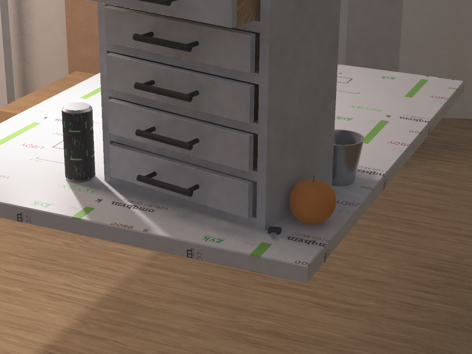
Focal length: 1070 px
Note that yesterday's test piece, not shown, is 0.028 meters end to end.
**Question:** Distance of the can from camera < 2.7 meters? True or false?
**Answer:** true

